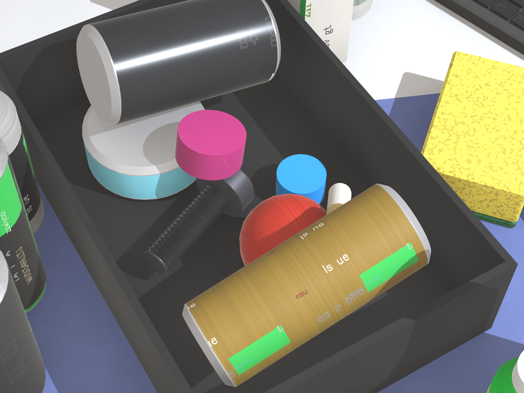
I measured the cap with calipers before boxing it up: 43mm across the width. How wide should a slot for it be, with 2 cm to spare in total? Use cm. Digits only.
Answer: 6.3
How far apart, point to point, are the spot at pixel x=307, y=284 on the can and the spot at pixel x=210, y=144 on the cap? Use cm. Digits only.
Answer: 13.8
